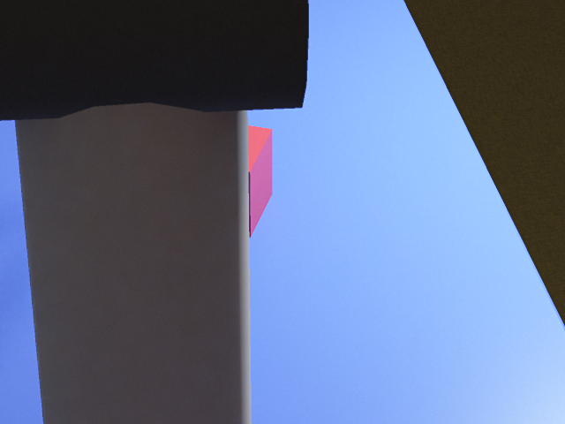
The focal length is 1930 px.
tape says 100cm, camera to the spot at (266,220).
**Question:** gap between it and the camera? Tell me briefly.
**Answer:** Using the given value, 100cm.

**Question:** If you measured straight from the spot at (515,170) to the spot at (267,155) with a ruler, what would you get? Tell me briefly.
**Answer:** I get 131.7cm.

